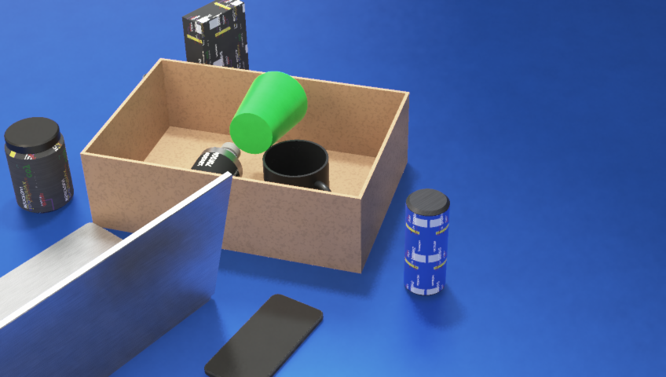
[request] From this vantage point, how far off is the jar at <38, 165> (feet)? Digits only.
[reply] 5
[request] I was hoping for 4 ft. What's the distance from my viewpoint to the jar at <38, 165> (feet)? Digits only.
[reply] 5
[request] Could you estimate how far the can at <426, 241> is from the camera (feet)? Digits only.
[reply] 4
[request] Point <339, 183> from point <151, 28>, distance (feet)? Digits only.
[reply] 2
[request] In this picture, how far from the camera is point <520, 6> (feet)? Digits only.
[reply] 7
